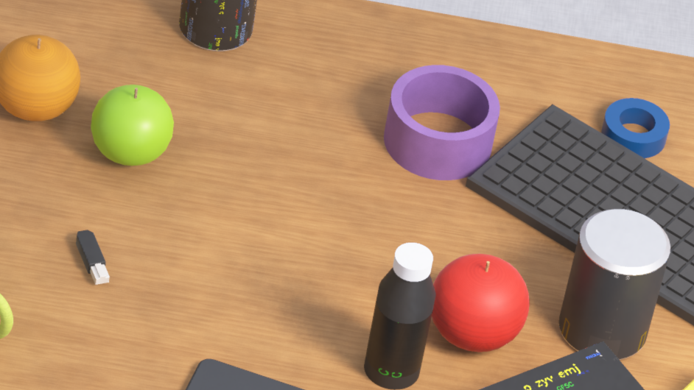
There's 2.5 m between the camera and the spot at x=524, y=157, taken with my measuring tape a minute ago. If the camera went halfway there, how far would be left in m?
Going by the figure you gave, it's 1.25 m.
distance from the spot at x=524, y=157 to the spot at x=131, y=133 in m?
Between the spot at x=524, y=157 and the spot at x=131, y=133, the distance is 0.29 m.
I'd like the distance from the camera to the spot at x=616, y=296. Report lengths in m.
The z-distance from the camera to the spot at x=616, y=296 is 2.33 m.
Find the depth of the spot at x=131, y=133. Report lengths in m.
In camera coordinates, the spot at x=131, y=133 has a depth of 2.43 m.
